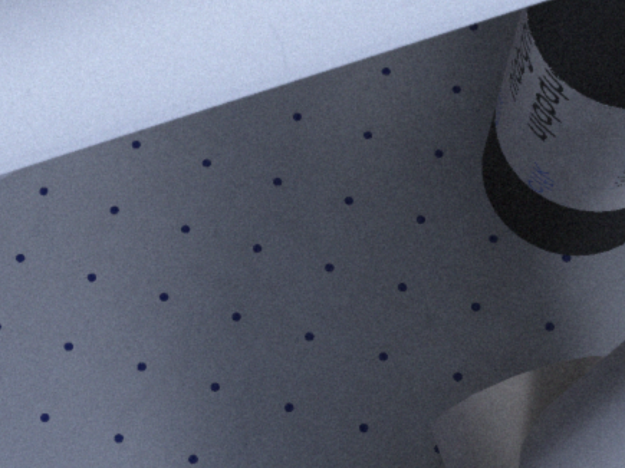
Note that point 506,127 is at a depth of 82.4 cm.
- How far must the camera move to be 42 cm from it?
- 40.4 cm.
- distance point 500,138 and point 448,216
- 6.4 cm.
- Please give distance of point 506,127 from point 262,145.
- 13 cm.
